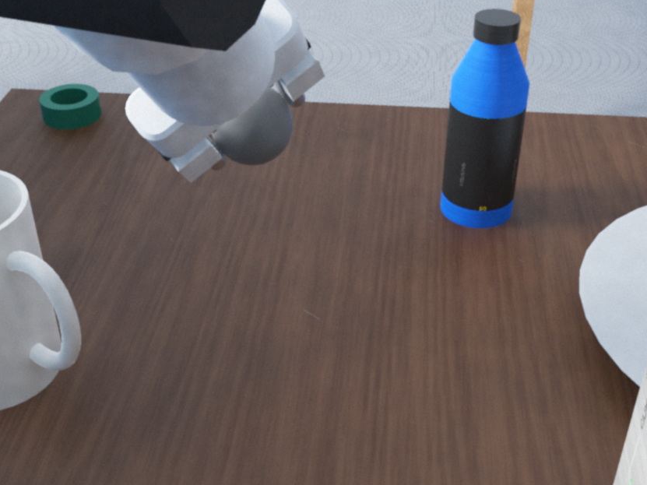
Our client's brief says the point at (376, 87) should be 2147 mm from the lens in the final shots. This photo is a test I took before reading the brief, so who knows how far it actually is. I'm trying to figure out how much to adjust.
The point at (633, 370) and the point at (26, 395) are 343 mm apart.
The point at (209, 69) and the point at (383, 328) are 273 mm apart.
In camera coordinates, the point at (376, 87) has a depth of 2497 mm.
